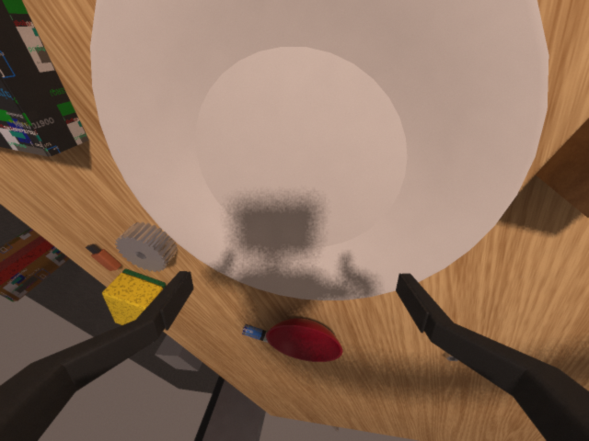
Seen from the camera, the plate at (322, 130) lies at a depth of 147 mm.
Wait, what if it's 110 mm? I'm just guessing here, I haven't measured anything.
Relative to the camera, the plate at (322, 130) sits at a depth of 147 mm.
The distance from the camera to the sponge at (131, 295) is 293 mm.
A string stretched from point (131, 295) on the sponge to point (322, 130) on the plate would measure 305 mm.
